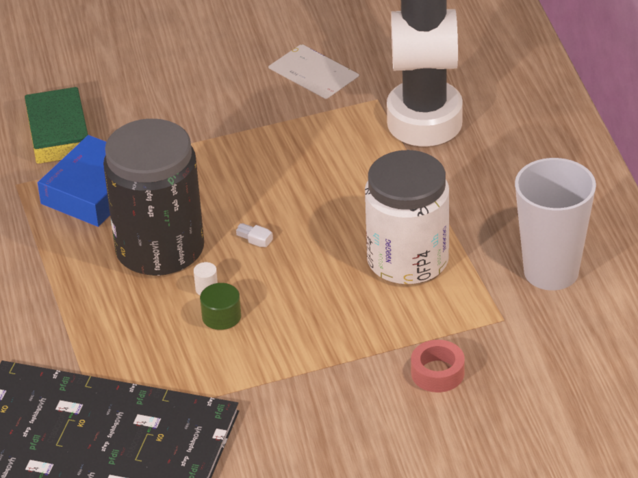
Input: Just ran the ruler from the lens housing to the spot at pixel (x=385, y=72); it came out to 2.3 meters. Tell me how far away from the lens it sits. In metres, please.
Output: 2.3 meters
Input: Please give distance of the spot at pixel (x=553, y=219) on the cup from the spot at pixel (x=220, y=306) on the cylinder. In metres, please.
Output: 0.3 meters
